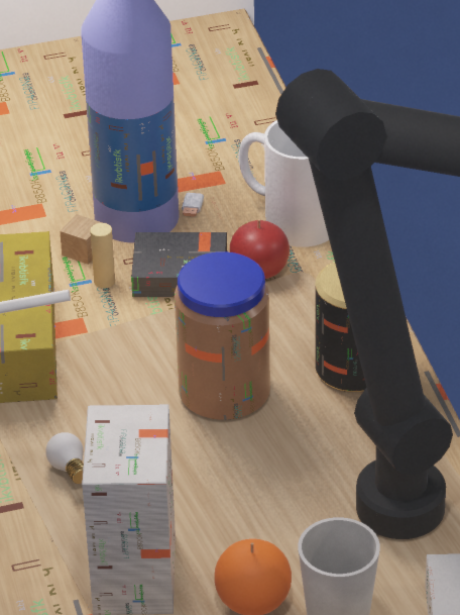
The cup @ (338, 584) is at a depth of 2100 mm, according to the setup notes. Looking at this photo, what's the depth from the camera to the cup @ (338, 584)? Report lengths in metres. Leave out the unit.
2.1
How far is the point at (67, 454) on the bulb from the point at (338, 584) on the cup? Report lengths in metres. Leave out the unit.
0.37
